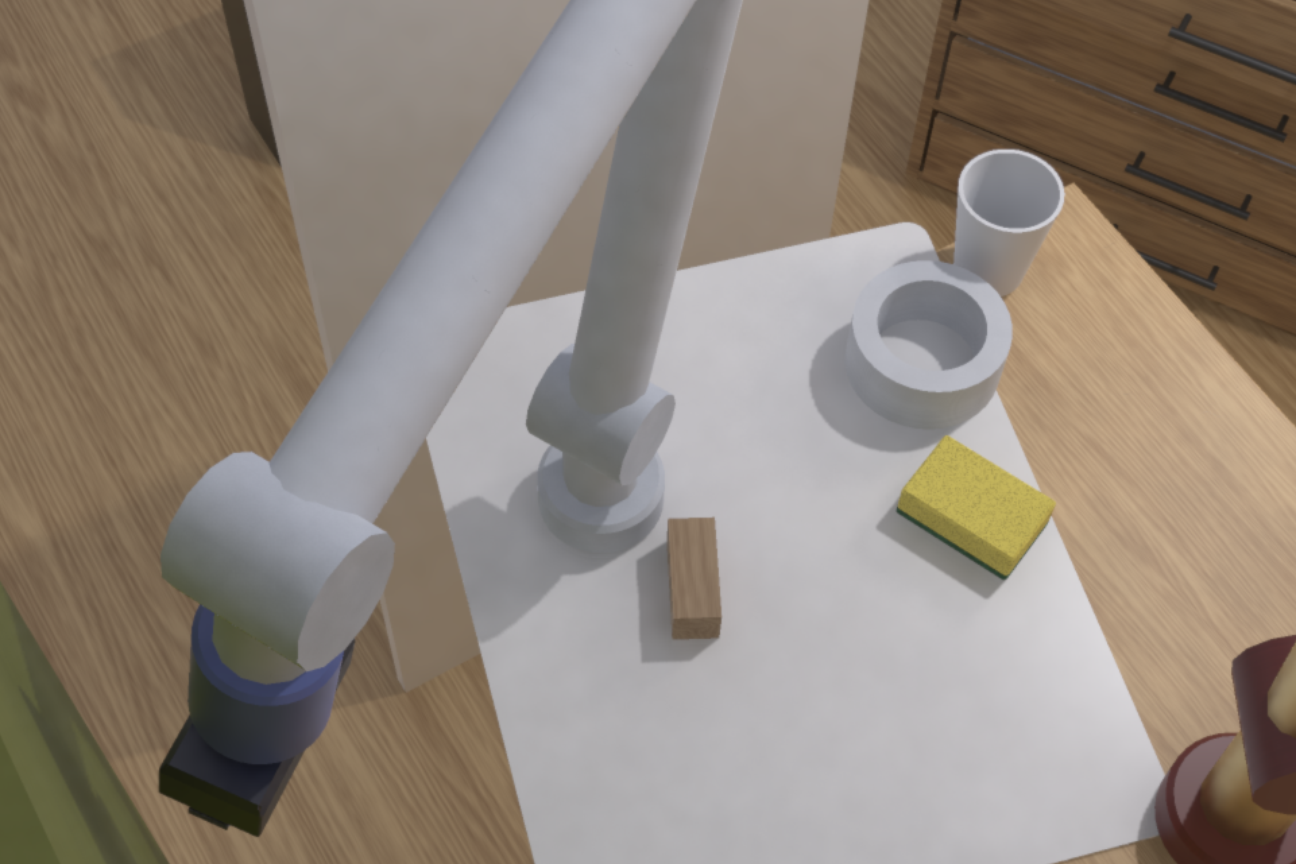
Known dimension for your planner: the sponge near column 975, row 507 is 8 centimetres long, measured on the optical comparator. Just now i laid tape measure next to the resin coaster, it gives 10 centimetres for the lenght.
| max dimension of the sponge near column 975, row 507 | 8 centimetres |
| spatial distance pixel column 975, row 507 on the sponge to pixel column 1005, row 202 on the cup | 22 centimetres |
